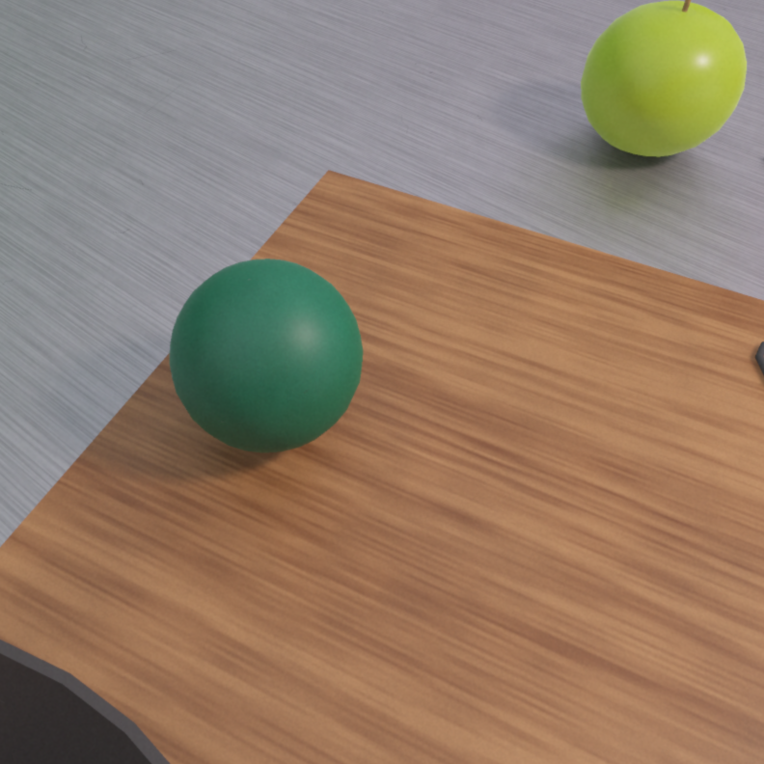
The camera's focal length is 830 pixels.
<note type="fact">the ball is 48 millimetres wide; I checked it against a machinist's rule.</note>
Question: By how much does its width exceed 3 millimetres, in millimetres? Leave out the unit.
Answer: 45

